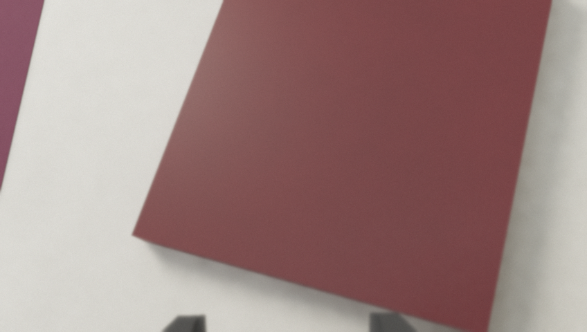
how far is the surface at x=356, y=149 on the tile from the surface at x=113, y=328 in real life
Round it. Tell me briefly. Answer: The distance is about 0.08 m.
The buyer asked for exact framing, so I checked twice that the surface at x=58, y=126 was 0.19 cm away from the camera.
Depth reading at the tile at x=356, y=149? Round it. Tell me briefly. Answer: Roughly 0.15 m from the viewpoint.
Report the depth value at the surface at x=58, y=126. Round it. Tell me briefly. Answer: That 0.19 cm doesn't fit this picture. I'd estimate 0.19 m.
